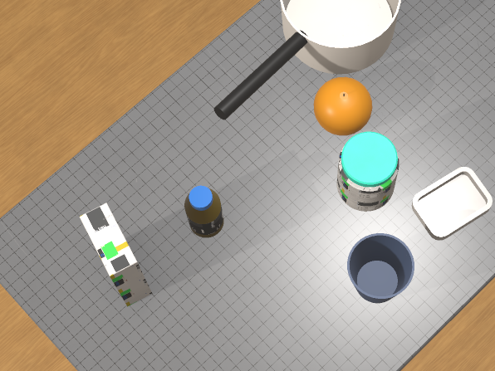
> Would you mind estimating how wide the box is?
4 cm
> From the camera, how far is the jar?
159 cm
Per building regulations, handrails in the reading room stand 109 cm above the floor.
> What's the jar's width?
8 cm
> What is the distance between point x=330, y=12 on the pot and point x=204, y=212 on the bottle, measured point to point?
38 cm
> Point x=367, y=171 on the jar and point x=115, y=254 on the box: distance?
34 cm
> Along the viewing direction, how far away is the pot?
179 cm
